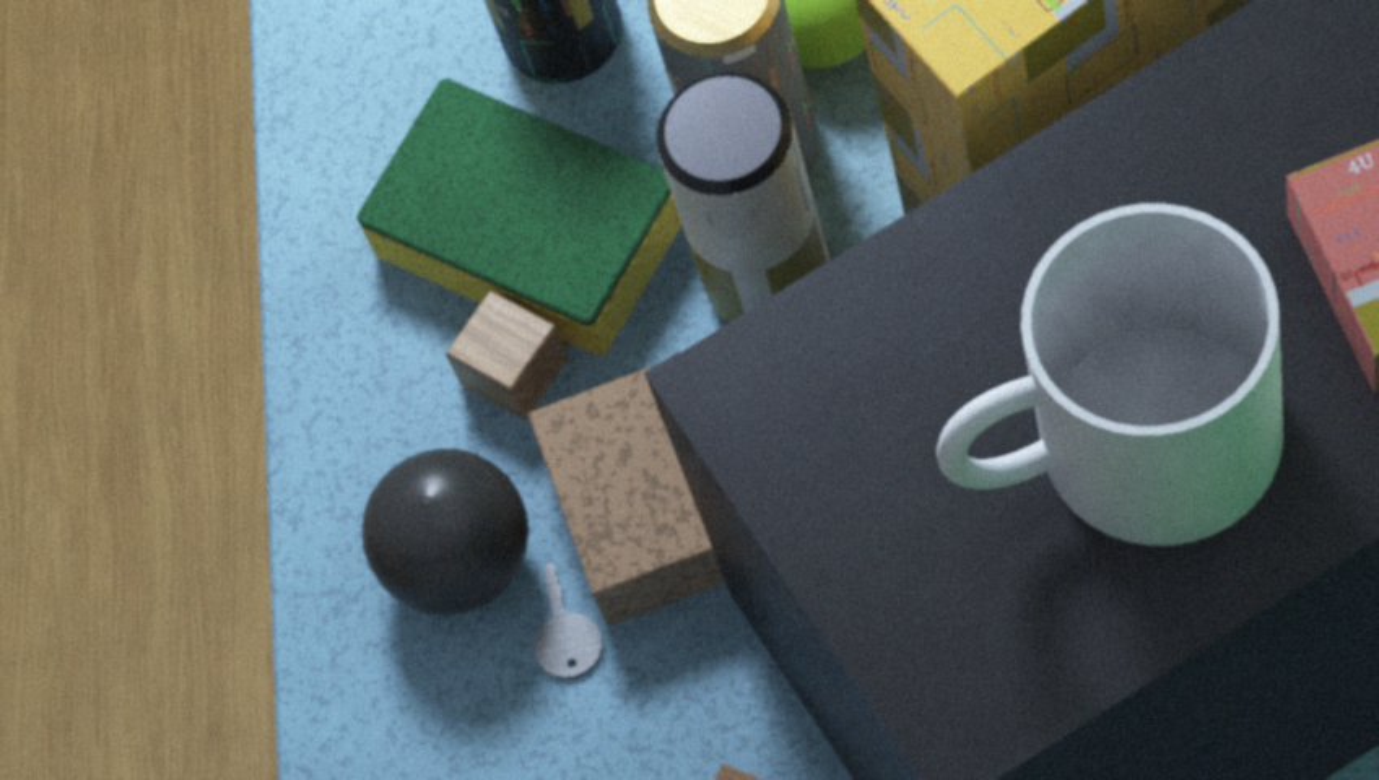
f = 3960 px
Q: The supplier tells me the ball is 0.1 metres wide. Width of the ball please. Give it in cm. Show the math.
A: True span = 10.0 cm (your figure)
There's nothing to calculate: the width is 10.0 cm.
